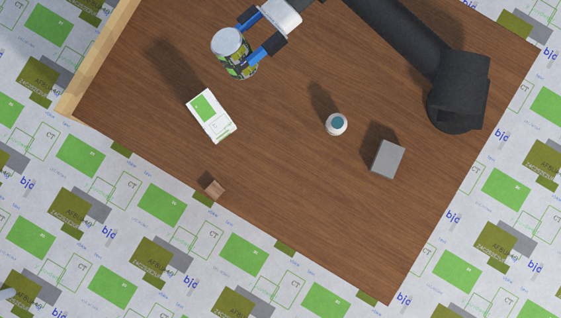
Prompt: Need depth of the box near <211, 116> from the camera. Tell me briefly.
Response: 3.22 meters, roughly.

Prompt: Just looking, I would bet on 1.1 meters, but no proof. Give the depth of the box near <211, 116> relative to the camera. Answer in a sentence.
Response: I'd say 3.22 meters.

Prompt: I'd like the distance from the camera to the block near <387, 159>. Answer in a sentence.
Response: I'd say 3.32 meters.

